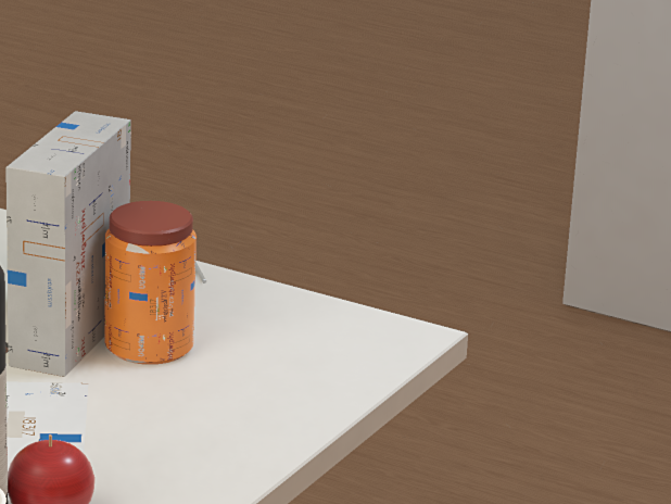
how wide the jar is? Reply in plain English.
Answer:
Probably around 0.08 m.
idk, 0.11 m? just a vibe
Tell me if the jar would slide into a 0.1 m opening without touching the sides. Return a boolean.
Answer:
true
